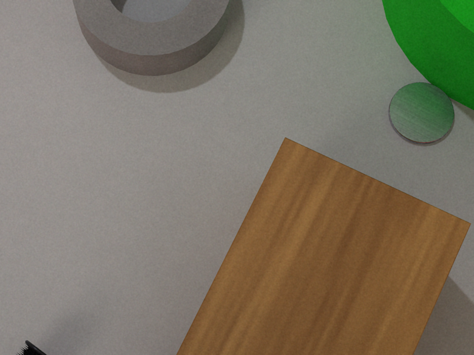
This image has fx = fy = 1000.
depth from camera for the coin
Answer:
About 13.8 in
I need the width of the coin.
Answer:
About 0.9 in
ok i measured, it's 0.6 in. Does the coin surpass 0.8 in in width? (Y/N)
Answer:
N
